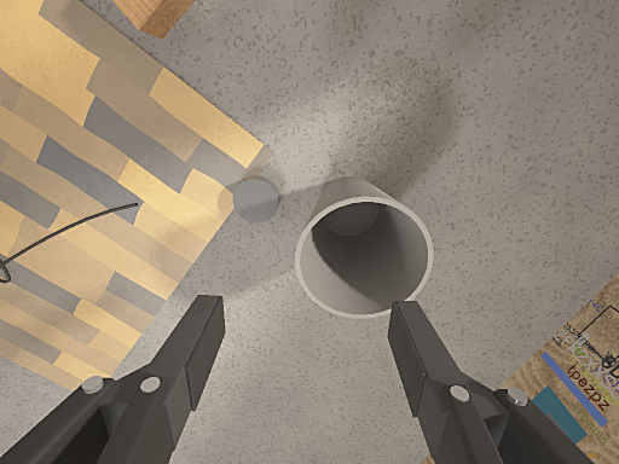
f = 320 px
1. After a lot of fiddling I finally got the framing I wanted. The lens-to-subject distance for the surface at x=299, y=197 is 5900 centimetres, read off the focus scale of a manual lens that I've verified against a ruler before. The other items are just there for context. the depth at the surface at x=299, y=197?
I think there's been a mix-up: it looks like 27.9 centimetres, not 5900 centimetres.
